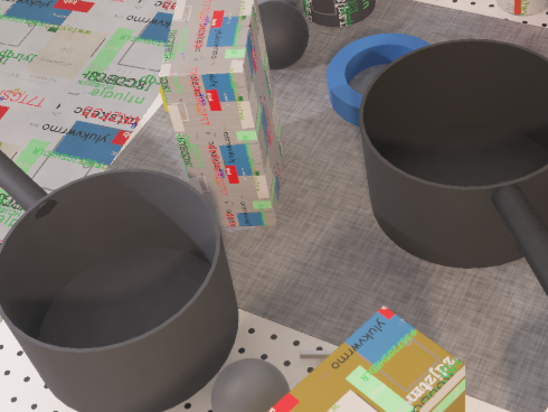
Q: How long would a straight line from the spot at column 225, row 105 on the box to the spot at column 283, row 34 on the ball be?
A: approx. 211 mm
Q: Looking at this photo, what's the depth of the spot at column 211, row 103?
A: approx. 730 mm
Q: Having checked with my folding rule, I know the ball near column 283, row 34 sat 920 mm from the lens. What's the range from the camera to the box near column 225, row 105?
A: approx. 732 mm
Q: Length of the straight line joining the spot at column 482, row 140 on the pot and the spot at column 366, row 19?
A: approx. 215 mm
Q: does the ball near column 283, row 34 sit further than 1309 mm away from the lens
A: no
